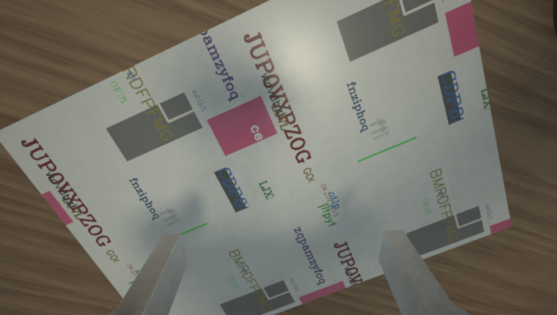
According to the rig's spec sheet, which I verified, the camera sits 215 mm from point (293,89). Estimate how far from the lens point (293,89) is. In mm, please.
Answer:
215mm
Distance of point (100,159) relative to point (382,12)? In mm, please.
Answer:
roughly 265mm
